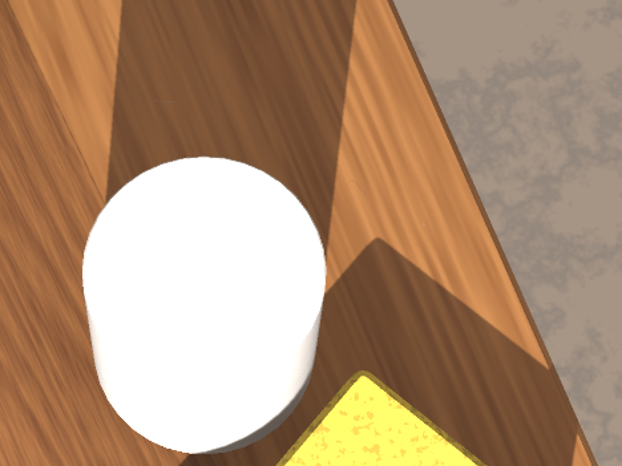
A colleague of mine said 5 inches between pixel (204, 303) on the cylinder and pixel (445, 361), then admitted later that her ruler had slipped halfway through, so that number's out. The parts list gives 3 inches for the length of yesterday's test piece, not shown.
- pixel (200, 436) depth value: 26 inches
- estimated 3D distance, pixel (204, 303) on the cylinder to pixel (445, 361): 4 inches
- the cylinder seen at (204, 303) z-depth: 24 inches
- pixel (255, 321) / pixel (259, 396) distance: 1 inch
